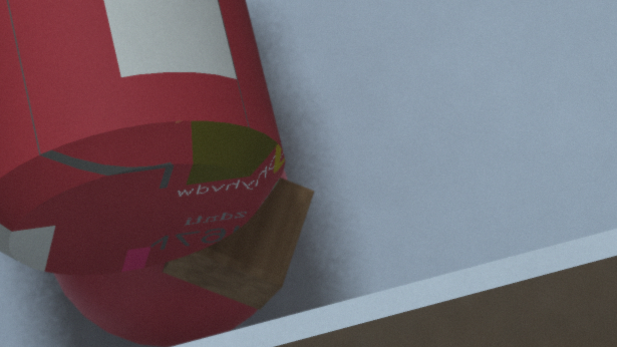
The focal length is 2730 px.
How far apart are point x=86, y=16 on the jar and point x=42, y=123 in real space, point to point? 0.022m.
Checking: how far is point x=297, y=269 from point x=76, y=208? 0.129m.
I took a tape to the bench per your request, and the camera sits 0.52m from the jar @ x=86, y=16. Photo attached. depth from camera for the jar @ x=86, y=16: 0.52m.
